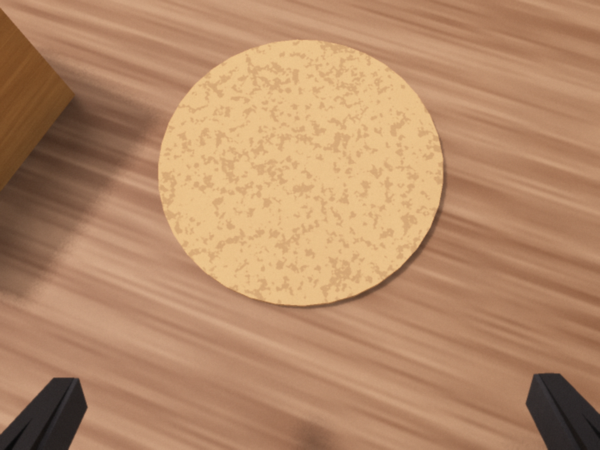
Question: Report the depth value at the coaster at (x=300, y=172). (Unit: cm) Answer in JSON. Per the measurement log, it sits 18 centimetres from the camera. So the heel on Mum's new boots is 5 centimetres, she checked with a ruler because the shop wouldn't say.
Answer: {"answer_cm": 18}

